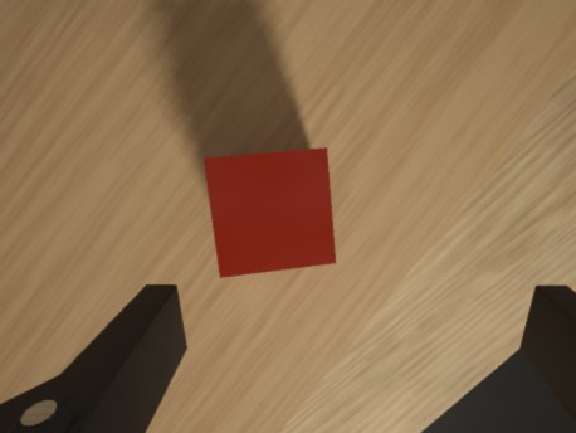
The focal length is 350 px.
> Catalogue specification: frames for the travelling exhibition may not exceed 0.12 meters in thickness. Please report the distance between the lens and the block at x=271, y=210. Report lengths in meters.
0.13 meters
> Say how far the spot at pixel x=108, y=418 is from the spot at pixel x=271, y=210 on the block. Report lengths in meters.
0.079 meters
